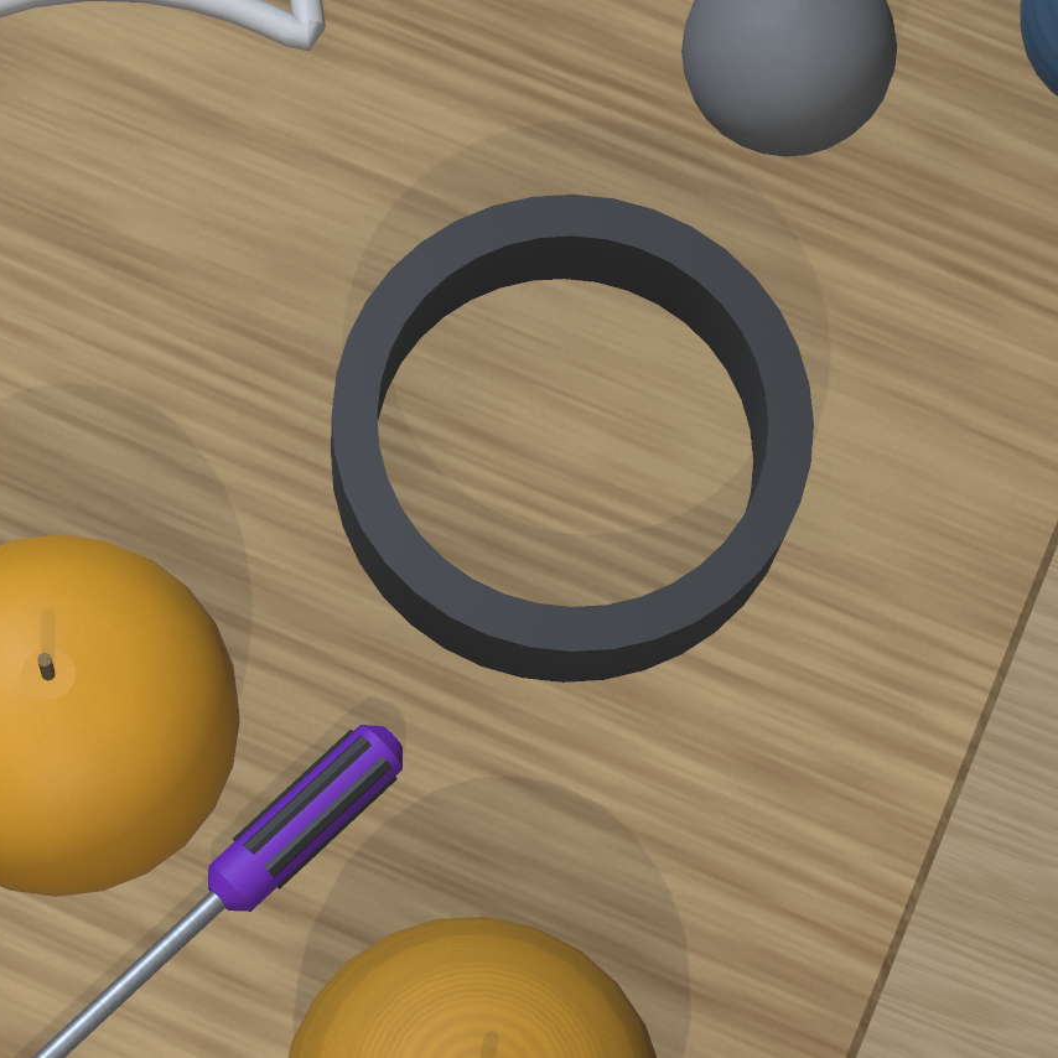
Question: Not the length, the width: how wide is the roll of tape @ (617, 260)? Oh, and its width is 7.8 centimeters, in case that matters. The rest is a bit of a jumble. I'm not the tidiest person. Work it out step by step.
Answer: True size ≈ 7.8 cm (from the question)
So the width is 7.8 cm.
